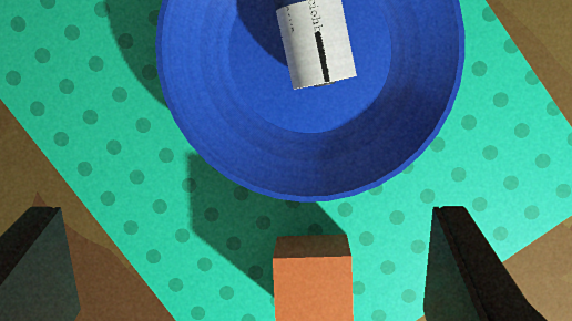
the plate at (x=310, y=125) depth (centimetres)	31.4
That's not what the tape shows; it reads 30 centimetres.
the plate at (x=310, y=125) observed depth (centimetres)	30
